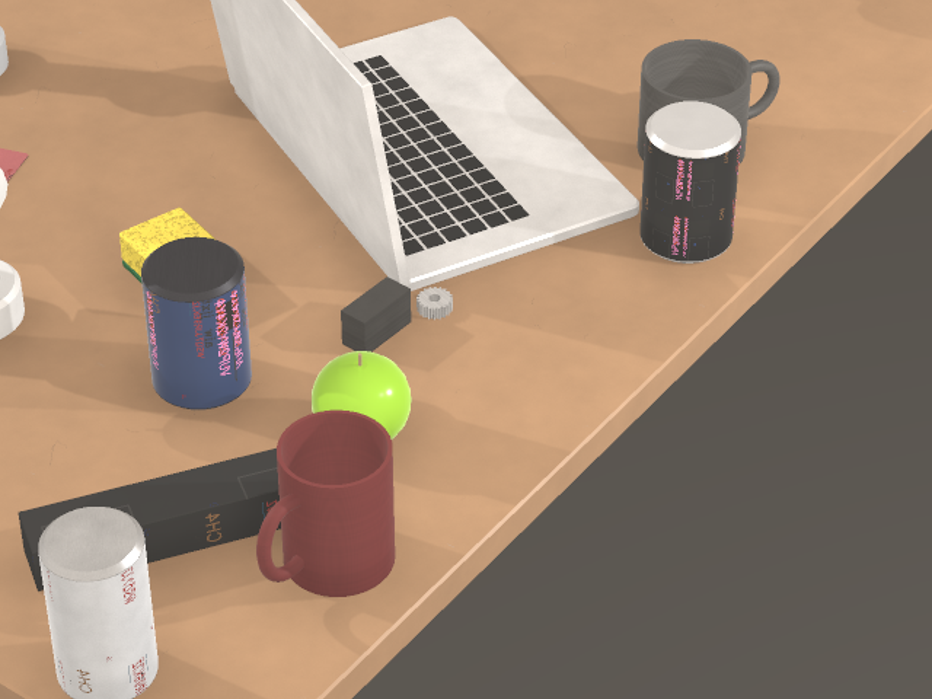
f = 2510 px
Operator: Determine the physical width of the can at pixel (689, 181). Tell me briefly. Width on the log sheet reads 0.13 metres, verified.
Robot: Using the given value, 0.13 metres.
